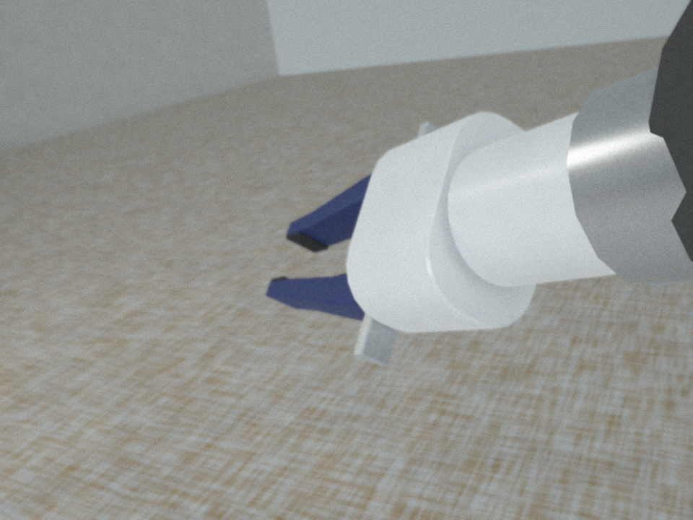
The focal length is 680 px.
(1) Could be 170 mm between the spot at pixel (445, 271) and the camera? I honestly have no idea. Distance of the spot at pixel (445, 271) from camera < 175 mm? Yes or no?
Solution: No
